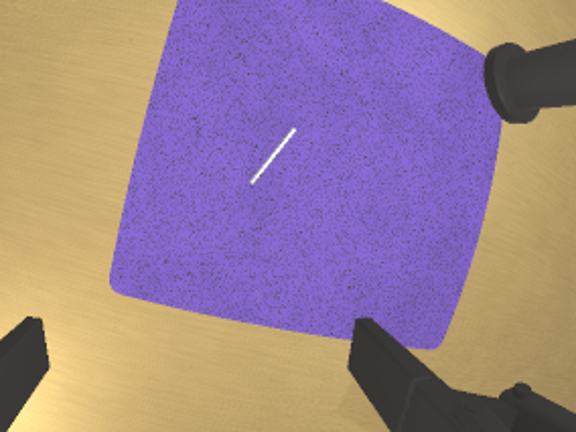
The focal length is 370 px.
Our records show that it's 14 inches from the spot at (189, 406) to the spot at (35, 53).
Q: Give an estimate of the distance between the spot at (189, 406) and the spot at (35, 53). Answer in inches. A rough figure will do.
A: 14
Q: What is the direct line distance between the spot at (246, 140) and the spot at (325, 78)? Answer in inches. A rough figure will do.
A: 4
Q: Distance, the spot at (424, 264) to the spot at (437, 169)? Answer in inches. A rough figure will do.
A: 4
